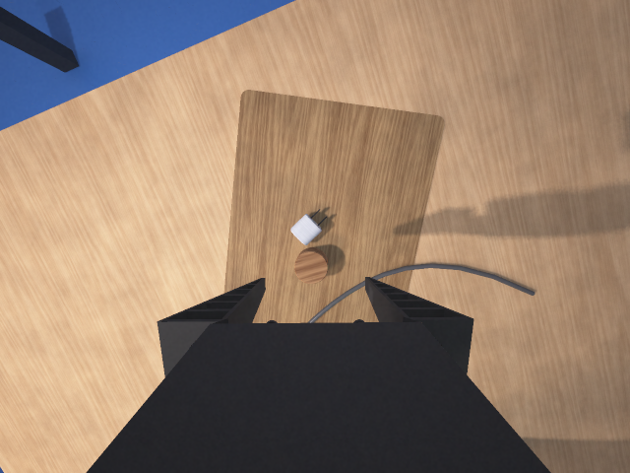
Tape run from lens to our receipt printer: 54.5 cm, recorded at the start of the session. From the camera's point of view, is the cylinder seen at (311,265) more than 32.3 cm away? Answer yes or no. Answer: No
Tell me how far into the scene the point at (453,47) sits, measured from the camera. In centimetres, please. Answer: 25.8 cm
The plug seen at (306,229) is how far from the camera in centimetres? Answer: 27.3 cm
